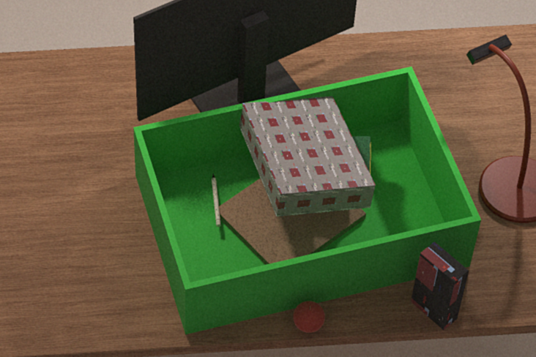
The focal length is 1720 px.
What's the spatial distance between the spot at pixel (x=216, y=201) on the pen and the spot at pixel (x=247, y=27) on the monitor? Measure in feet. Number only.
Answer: 1.2
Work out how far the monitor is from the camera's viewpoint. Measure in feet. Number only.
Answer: 11.5
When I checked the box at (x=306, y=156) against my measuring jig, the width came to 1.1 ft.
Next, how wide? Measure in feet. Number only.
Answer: 1.1
